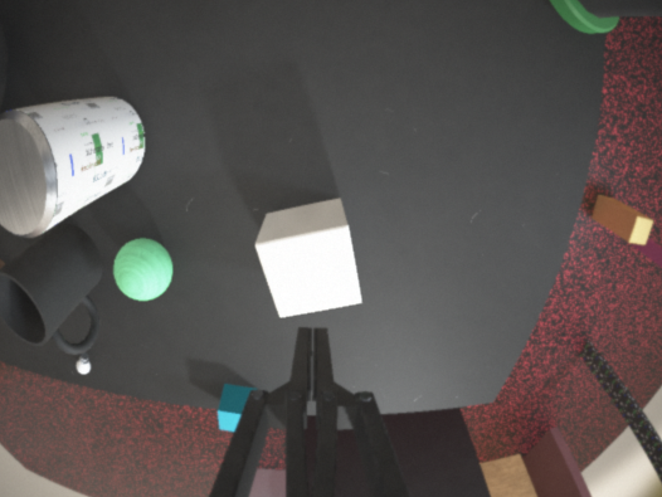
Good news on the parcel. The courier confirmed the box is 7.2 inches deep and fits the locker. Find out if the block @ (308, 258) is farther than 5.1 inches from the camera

Yes.

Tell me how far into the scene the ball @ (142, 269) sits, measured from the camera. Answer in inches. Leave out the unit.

8.2

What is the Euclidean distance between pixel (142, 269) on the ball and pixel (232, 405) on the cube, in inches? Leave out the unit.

7.1

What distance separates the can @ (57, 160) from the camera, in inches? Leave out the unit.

4.4

